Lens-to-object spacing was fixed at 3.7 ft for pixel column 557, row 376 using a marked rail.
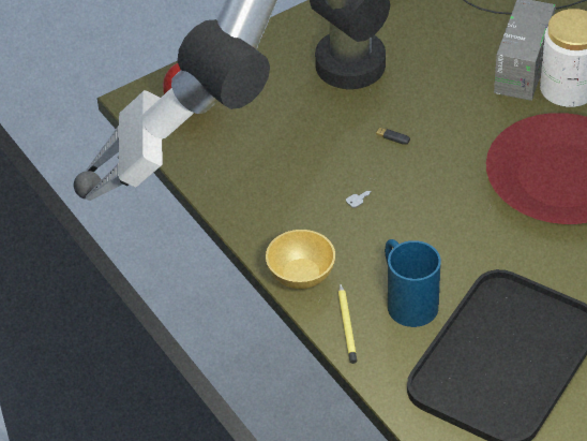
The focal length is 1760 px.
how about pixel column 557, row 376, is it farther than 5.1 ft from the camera No.
